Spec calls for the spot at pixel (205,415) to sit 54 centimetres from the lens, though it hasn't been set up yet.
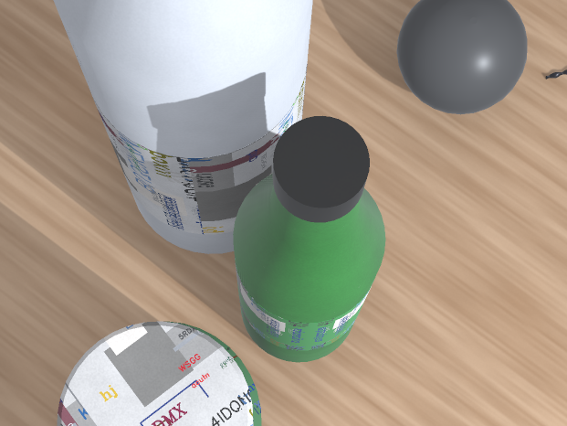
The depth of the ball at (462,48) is 52.8 centimetres.
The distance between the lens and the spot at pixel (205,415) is 41.7 centimetres.
